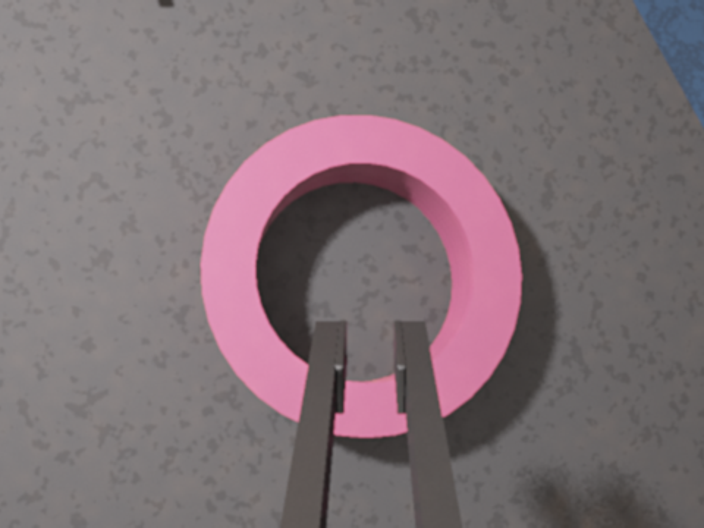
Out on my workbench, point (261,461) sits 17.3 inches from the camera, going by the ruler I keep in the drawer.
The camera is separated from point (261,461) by 17.3 inches.
